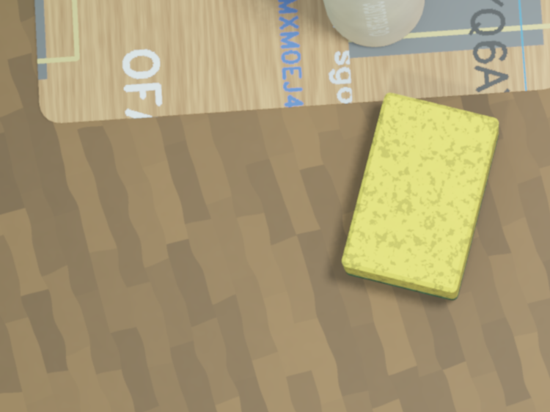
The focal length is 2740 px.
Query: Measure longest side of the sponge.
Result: about 0.1 metres
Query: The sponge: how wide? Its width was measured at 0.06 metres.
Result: 0.06 metres
